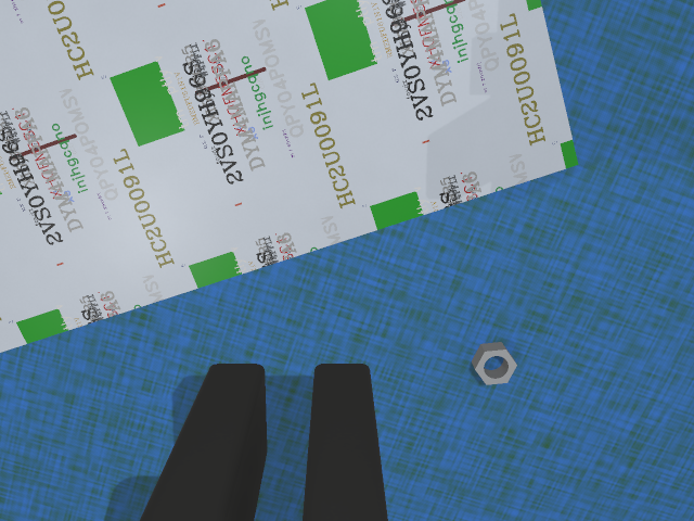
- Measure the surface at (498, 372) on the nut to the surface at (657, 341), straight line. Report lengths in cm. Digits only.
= 7.3
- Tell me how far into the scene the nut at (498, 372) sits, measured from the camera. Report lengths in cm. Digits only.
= 28.5
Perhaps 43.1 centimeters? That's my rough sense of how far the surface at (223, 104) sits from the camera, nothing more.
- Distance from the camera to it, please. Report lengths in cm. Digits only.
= 25.5
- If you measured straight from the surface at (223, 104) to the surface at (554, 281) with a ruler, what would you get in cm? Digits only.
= 15.8
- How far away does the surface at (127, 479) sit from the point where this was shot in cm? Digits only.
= 30.3
